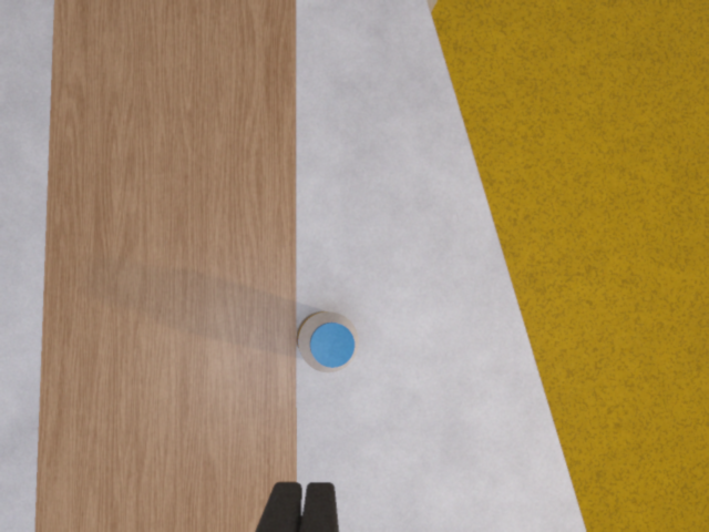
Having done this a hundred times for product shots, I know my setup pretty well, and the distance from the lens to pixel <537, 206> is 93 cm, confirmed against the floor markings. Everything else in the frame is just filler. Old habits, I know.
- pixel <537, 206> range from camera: 93 cm
